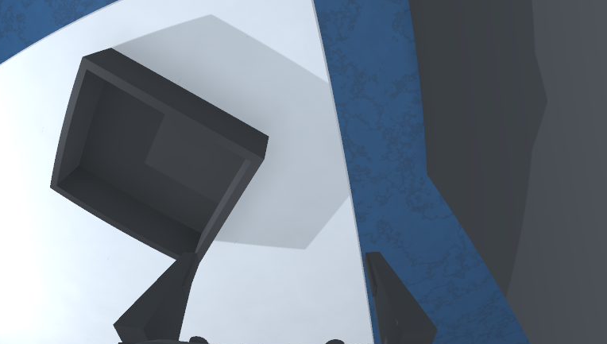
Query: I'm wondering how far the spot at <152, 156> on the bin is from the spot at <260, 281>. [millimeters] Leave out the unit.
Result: 200
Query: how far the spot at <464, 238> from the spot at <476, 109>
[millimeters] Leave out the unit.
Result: 865
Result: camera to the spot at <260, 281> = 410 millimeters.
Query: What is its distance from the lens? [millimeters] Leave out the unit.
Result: 410
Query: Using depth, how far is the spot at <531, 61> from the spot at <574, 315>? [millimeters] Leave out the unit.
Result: 413
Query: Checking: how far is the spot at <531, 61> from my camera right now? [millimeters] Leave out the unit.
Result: 435
